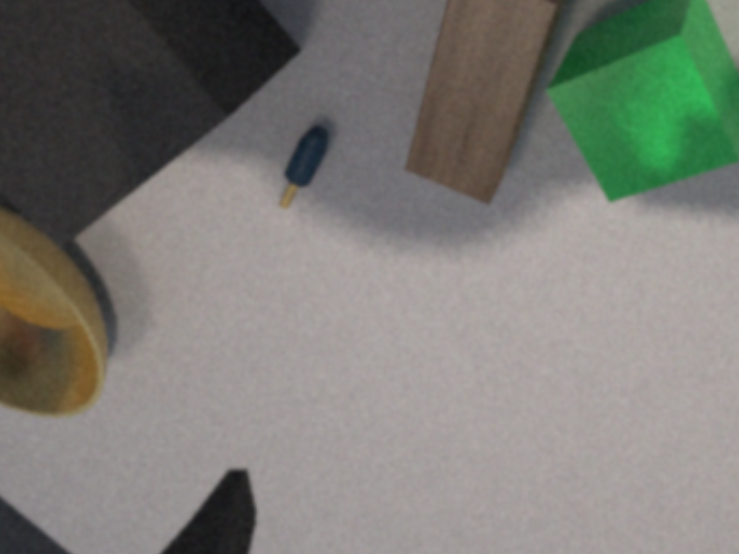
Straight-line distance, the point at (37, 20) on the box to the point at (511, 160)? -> about 0.155 m
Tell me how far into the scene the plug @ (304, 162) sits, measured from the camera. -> about 0.313 m
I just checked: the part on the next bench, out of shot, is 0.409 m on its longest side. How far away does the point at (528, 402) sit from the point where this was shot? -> about 0.362 m
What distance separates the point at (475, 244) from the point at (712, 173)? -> about 0.094 m
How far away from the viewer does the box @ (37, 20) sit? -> about 0.268 m
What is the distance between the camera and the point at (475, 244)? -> about 0.319 m
